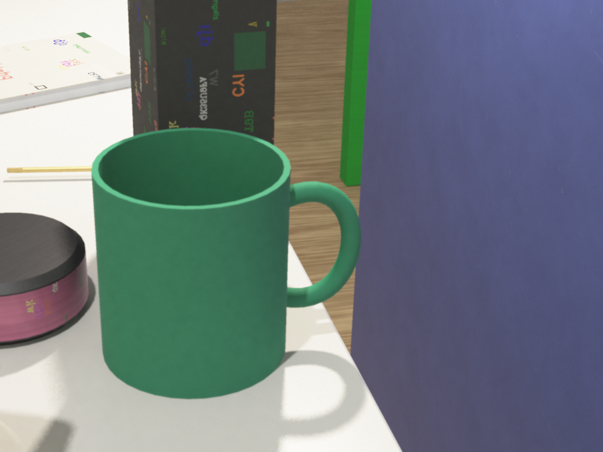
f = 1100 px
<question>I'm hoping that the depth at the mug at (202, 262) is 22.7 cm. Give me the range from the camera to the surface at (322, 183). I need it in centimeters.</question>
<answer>About 51.7 cm.</answer>
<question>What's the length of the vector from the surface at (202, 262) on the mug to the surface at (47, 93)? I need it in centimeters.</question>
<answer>About 40 cm.</answer>
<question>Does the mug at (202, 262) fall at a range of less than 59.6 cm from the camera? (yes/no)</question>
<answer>Yes.</answer>
